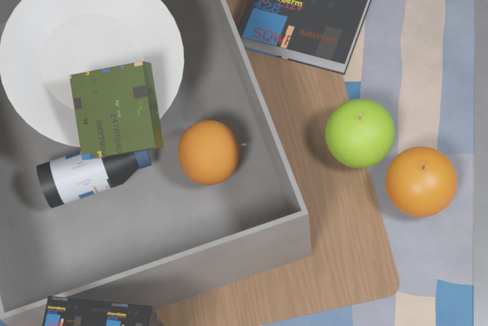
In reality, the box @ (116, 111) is 8.2cm wide.
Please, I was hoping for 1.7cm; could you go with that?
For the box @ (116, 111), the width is 8.2cm.
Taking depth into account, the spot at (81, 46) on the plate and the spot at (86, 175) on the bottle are 13.5cm apart.
